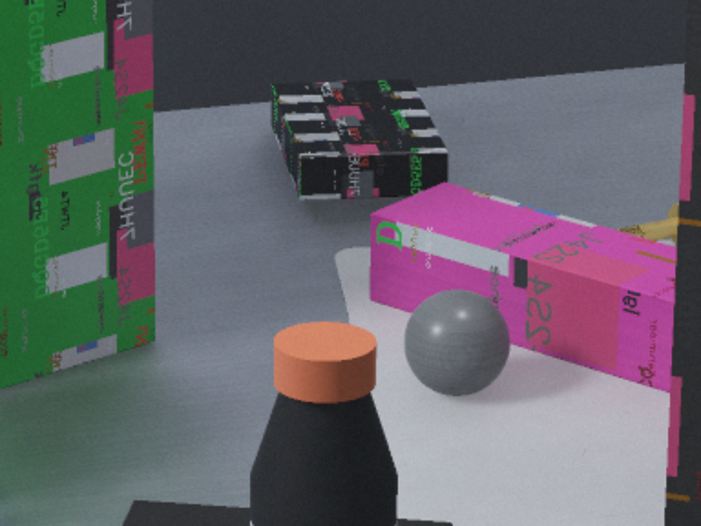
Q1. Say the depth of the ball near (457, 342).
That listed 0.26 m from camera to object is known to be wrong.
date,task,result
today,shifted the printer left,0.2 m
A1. It's about 1.38 m away.

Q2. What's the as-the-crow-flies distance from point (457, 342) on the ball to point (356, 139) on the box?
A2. 0.25 m

